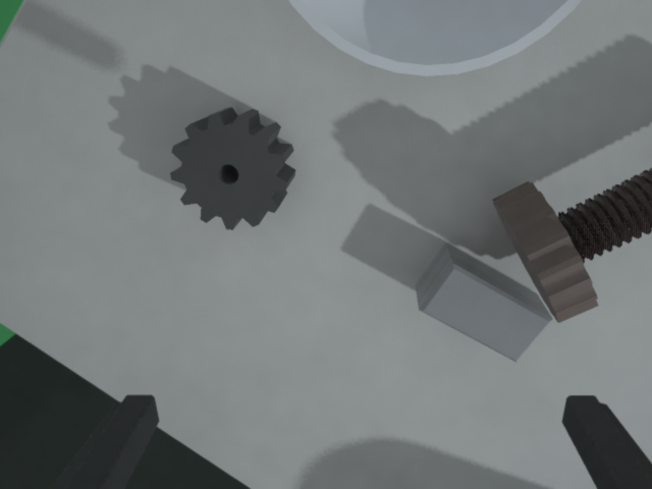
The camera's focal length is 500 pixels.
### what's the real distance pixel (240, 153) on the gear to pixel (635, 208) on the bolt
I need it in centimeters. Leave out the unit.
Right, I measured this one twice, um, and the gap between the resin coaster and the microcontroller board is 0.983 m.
13

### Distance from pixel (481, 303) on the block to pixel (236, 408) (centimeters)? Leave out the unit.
12.7

